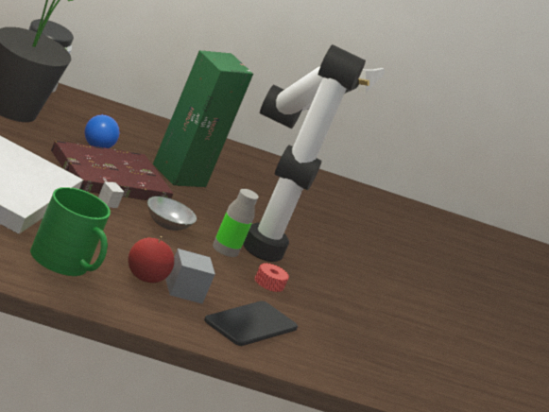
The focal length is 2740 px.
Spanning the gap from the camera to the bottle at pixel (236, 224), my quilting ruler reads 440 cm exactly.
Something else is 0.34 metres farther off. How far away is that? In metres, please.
4.74
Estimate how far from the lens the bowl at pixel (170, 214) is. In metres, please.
4.47
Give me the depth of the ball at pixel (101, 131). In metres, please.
4.57
